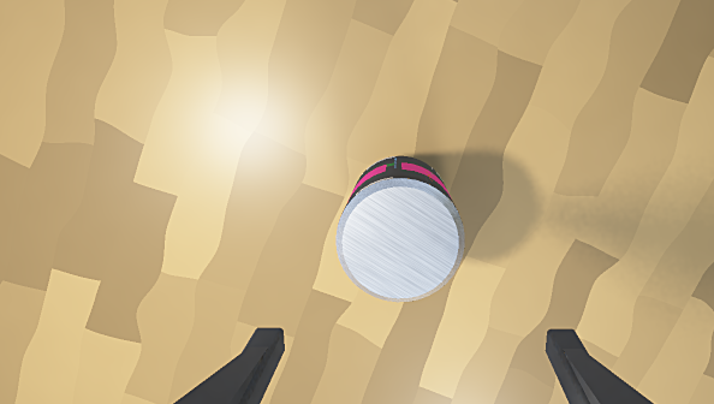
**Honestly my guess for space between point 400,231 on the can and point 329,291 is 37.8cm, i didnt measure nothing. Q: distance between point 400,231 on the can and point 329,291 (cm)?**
14.8cm.

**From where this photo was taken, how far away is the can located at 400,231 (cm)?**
27.9cm.

